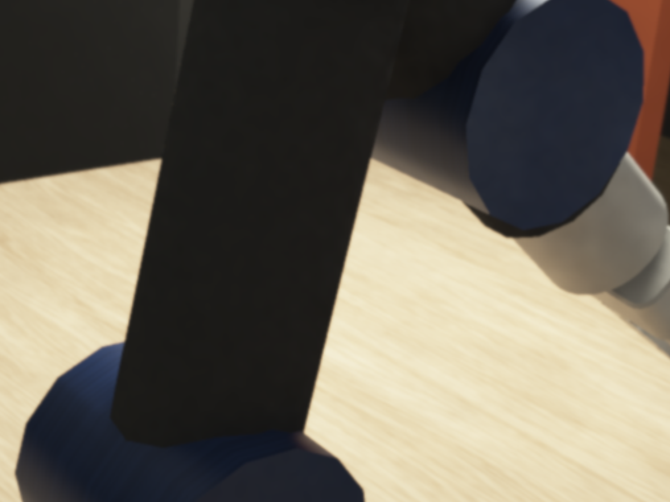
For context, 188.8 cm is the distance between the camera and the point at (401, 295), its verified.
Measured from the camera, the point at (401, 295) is 188.8 cm away.
